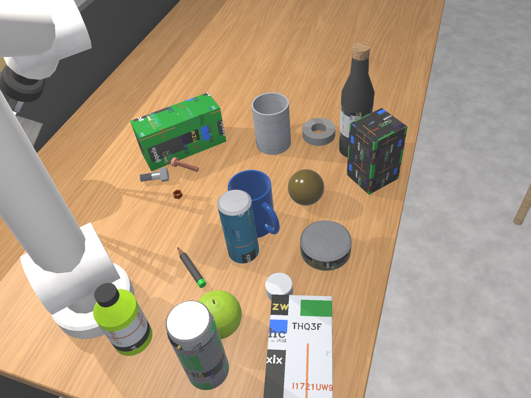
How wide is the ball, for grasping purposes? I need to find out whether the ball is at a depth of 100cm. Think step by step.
Depth ≈ 85.8 cm
Edge pixels: (287, 187), (324, 187)
Span in the image = 324 - 287 = 37 px
Focal length ≈ 480 px
True span = depth × span in the image / focal length = 85.8 × 37 / 480 = 6.6 cm
